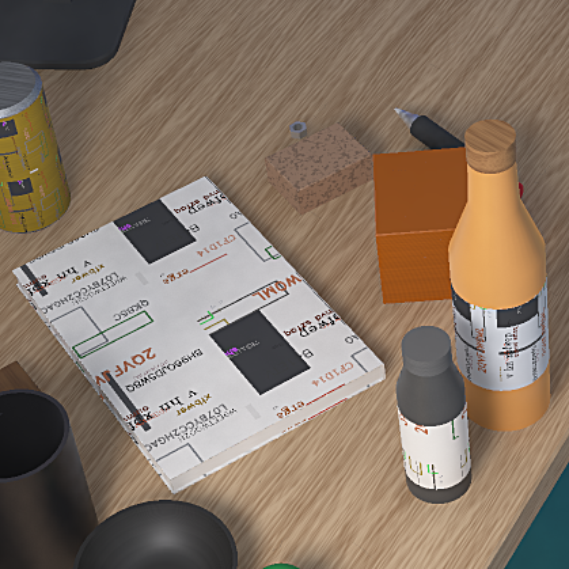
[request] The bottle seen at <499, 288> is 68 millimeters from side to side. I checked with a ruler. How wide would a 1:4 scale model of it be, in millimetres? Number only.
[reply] 17
